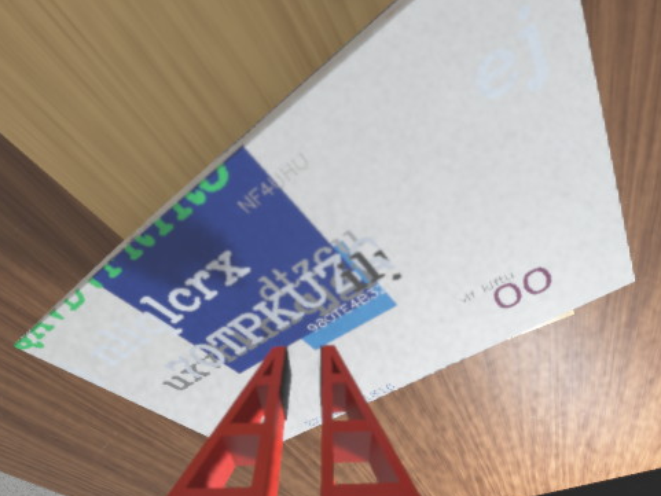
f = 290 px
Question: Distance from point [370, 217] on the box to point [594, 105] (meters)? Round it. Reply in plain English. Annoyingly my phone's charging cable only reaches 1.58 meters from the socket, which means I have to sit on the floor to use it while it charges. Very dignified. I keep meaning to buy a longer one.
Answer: Approximately 0.07 meters.

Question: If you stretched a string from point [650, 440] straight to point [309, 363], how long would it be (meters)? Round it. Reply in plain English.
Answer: That's roughly 0.52 meters.

